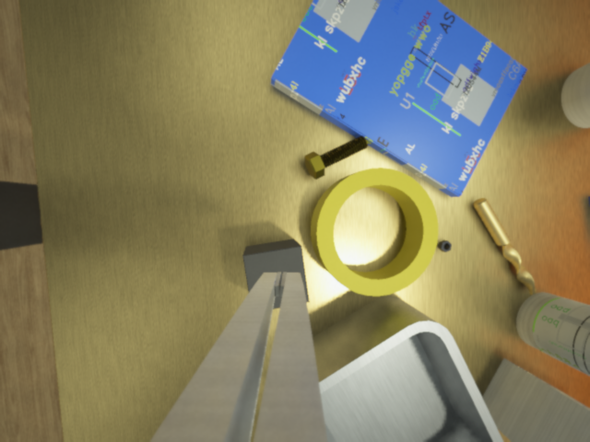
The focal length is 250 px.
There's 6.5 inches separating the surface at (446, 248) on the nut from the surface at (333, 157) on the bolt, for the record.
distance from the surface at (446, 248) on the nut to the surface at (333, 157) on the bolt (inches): 6.5
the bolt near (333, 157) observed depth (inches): 9.3
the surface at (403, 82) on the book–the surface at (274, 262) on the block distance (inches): 8.6
